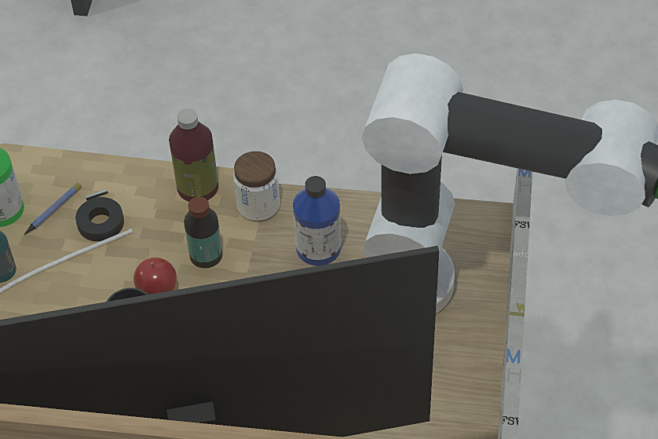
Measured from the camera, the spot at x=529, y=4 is 3.79 m away.
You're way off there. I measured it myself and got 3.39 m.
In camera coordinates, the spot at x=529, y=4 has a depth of 3.39 m.
